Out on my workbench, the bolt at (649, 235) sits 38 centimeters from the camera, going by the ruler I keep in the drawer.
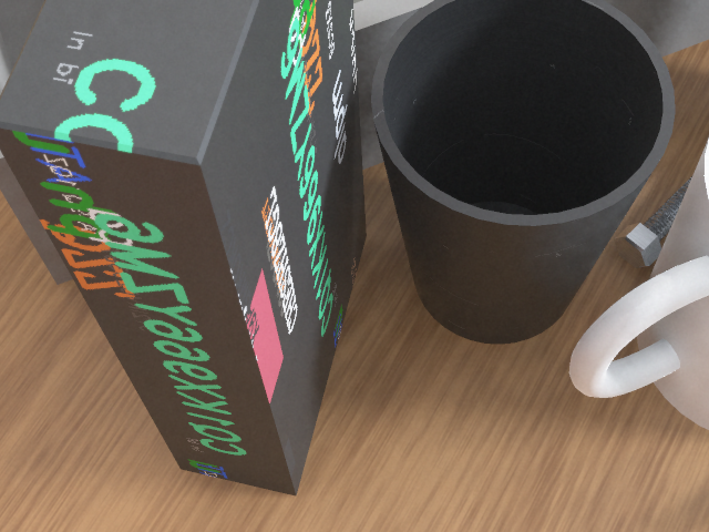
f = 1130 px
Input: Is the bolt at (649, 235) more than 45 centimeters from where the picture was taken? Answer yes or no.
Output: No
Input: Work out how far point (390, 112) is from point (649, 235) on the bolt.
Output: Measured point to point, point (649, 235) on the bolt and point (390, 112) are 11.3 centimeters apart.
